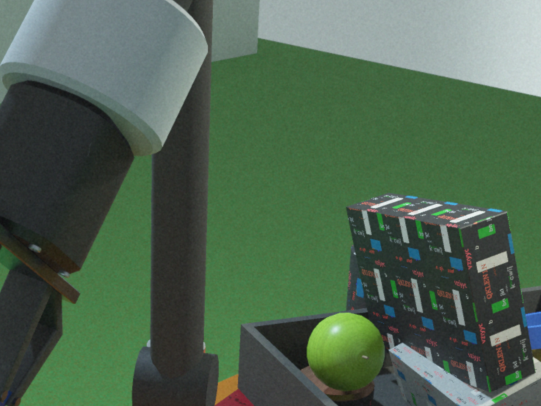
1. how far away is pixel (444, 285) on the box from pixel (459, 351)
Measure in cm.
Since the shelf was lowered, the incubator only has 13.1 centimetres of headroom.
Roughly 6.7 centimetres in a straight line.
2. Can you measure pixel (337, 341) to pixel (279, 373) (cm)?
That's roughly 7.3 centimetres.
